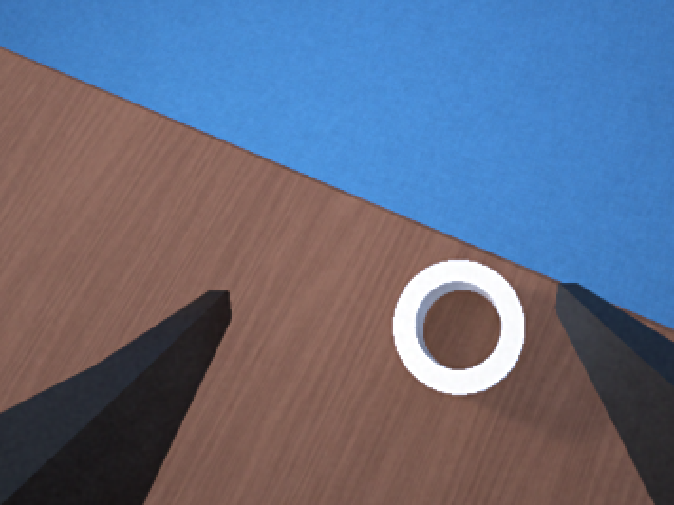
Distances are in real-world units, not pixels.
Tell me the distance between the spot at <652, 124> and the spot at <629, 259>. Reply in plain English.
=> 32.9cm or so.
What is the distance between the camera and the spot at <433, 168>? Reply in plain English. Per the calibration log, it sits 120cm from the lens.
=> No need to estimate: it's 120cm.
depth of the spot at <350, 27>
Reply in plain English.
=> That's 139cm.
